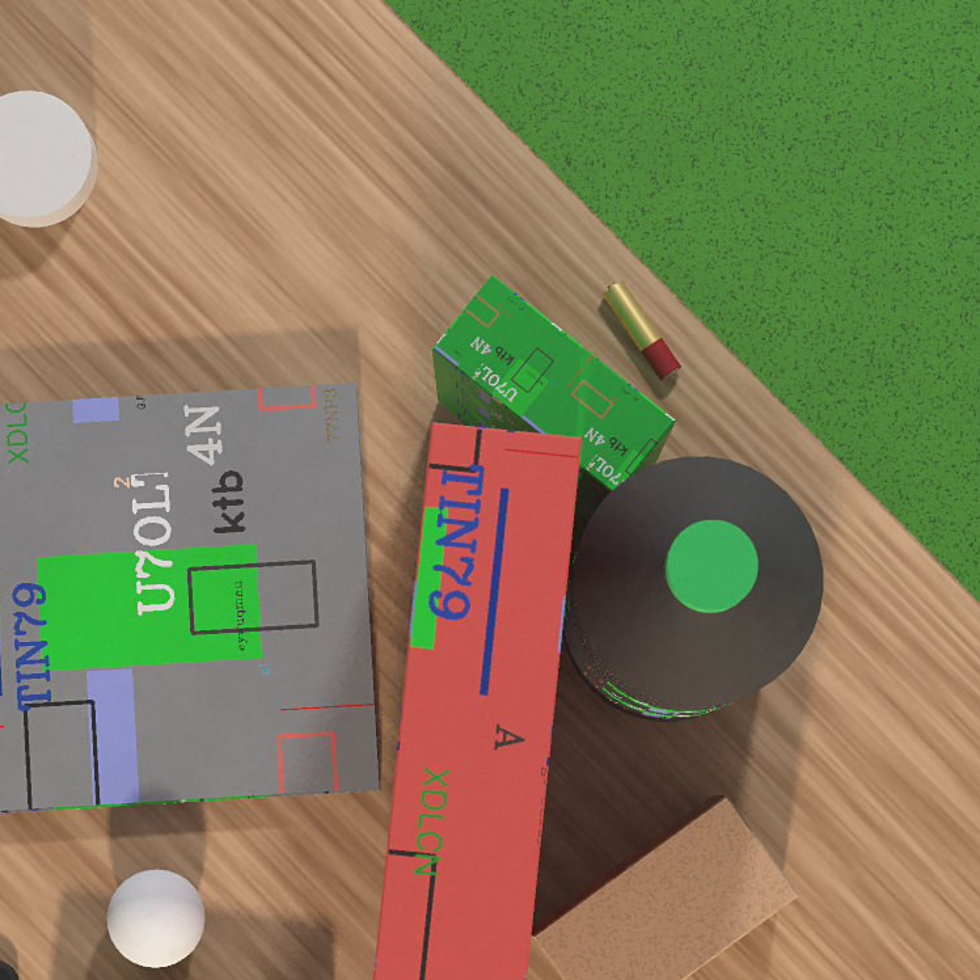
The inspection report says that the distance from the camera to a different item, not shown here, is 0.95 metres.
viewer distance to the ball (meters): 1.46
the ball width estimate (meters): 0.04
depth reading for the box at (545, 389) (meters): 1.34
